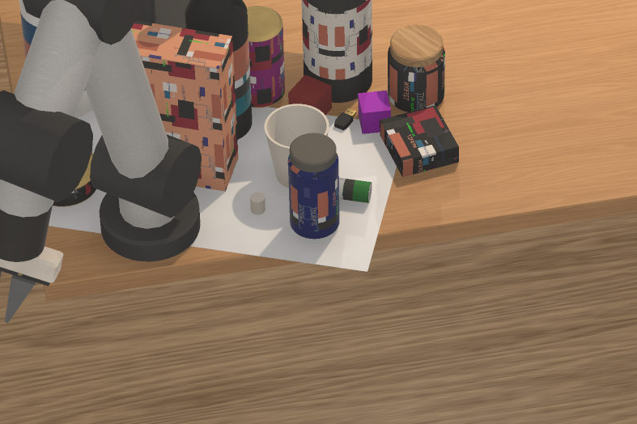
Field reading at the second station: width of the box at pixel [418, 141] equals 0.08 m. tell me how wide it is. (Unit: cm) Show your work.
Physical span ≈ 8.0 cm (your figure)
There's nothing to calculate: the width is 8.0 cm.
